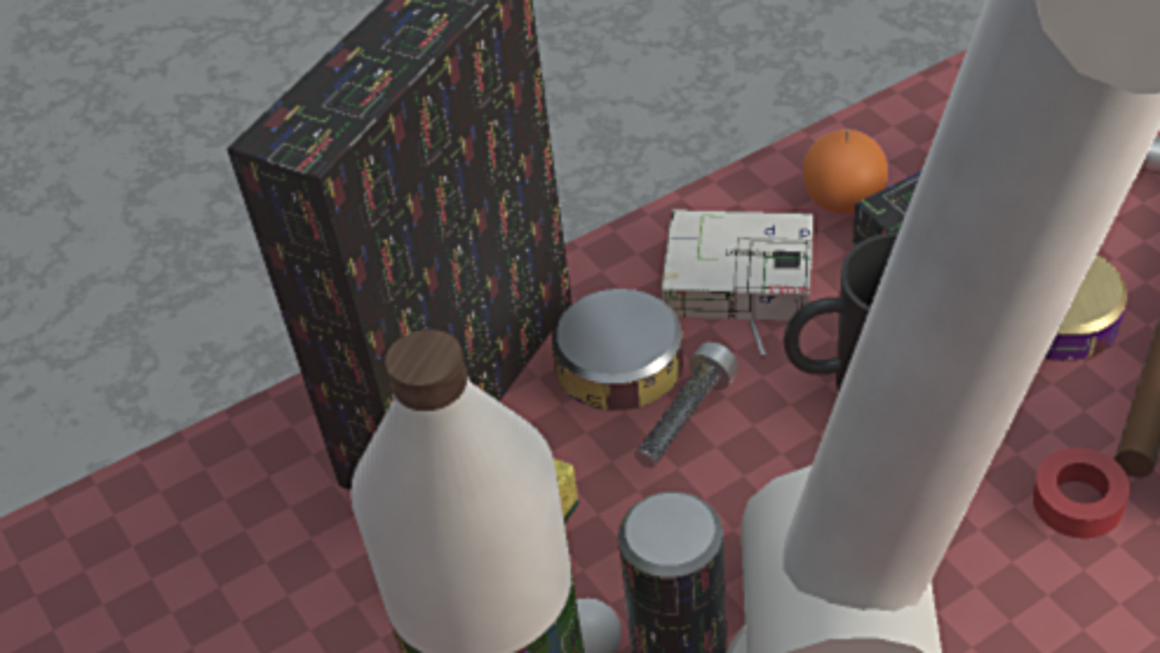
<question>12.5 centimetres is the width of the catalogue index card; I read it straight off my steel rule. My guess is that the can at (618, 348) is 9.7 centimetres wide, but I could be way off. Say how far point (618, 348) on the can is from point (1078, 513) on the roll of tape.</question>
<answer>about 30.7 centimetres</answer>
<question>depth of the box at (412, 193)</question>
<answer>about 83 centimetres</answer>
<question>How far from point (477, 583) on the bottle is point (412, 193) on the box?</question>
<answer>about 26.4 centimetres</answer>
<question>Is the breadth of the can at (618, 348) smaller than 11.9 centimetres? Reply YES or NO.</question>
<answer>YES</answer>
